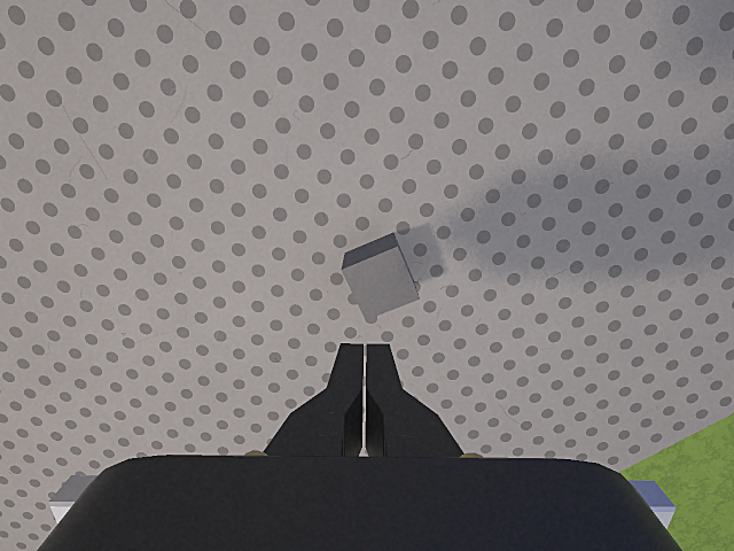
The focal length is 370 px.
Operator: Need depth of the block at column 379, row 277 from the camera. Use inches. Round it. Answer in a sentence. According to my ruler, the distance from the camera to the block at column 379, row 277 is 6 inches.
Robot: I'll go with the given 6 inches.
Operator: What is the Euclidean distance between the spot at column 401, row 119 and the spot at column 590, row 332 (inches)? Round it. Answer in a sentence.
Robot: It comes to 5 inches.
